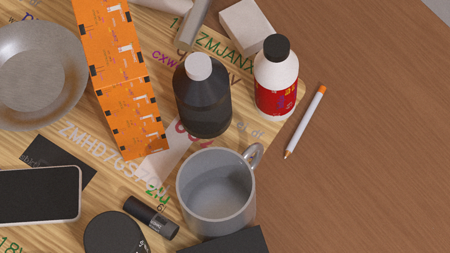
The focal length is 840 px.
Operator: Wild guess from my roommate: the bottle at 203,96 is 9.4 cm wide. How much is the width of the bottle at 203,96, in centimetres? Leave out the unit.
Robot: 6.4
